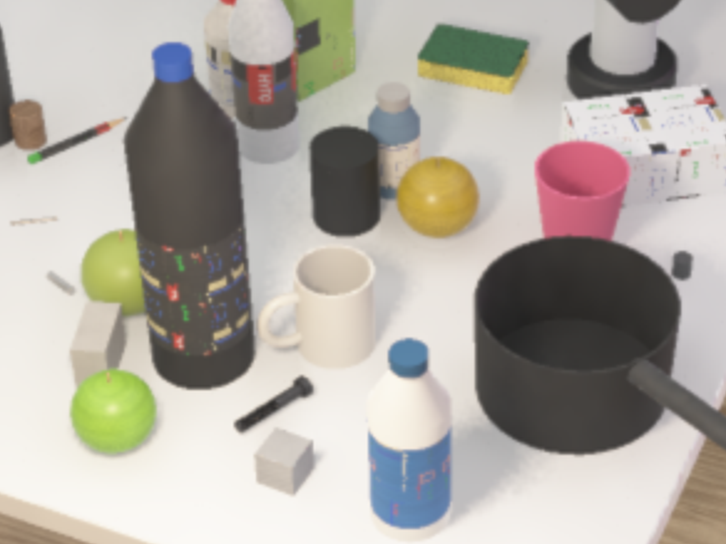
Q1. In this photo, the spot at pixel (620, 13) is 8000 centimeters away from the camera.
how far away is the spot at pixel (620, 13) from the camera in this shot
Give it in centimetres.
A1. That 8000 centimeters doesn't fit this picture. I'd estimate 185 centimeters.

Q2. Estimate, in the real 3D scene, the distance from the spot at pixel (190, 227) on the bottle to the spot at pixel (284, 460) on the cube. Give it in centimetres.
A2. 20 centimeters

